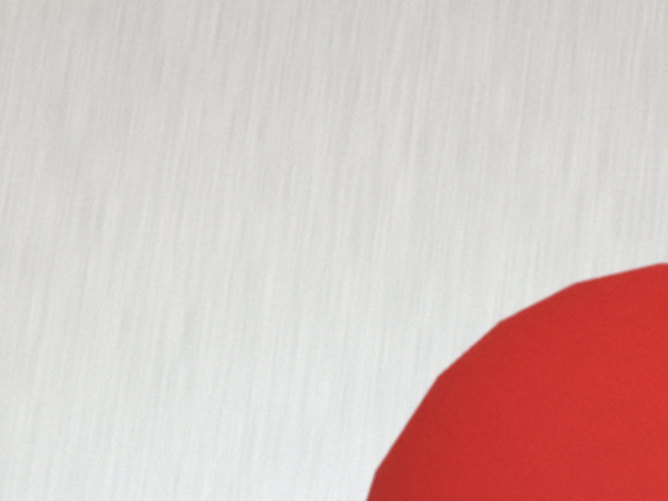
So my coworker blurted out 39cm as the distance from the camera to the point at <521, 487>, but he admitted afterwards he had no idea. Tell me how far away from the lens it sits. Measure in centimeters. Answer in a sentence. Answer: It's about 49.4 centimeters away.
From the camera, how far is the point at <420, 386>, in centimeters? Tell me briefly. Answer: 57.9 centimeters, roughly.
